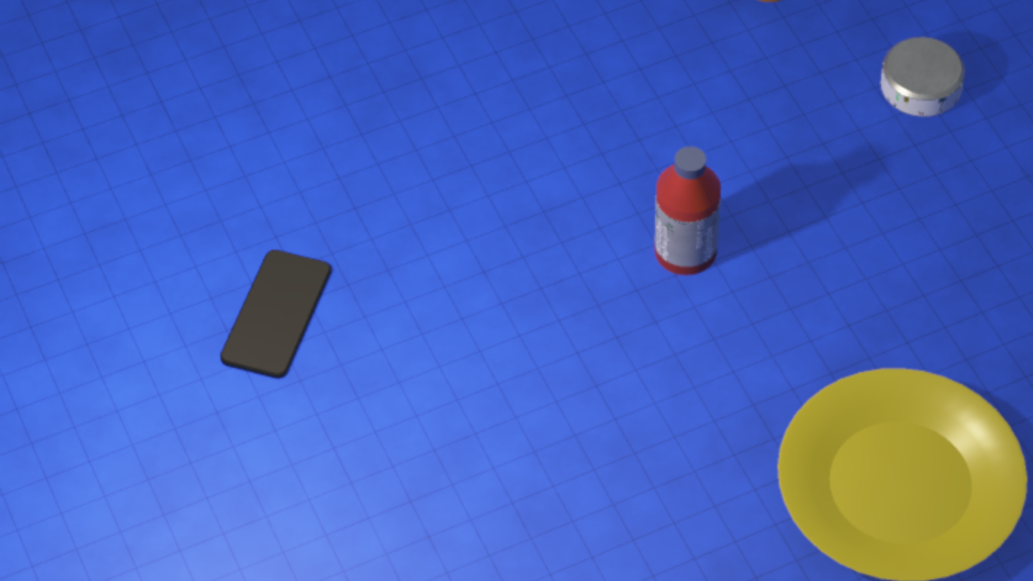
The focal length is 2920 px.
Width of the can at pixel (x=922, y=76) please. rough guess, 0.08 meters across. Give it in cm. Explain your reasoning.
Distance from the camera ≈ 300.9 cm
Edges: (881, 76), (963, 76)
Span in pixels = 963 - 881 = 82 px
Physical span = distance from the camera × span in pixels / focal length = 300.9 × 82 / 2920 = 8.4 cm
